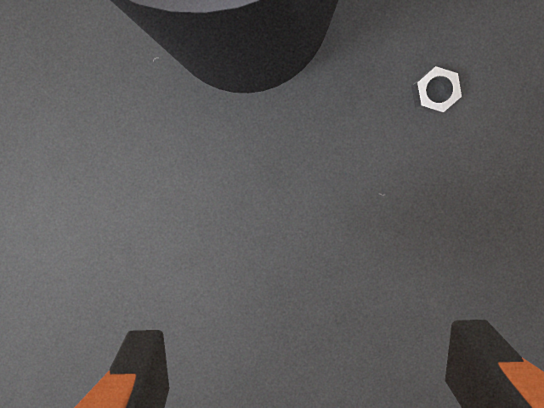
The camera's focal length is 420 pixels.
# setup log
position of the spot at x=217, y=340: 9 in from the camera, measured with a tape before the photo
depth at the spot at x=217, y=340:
9 in.
